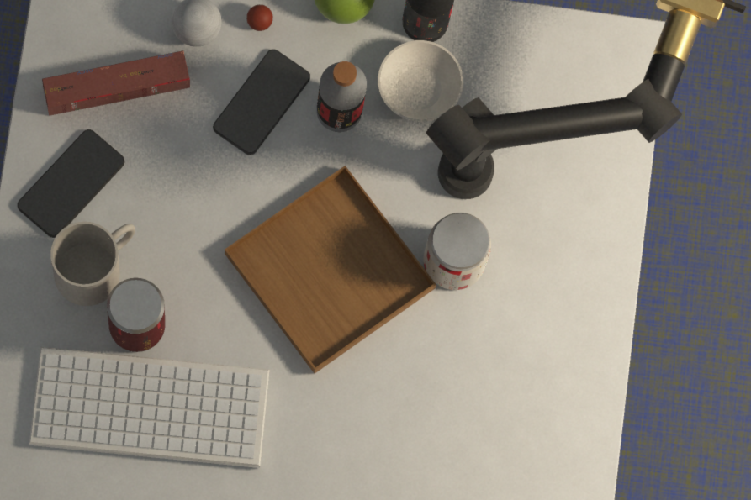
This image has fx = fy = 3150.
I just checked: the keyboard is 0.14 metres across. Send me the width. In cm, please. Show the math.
Physical size ≈ 14.0 cm, as given
So the width is 14.0 cm.
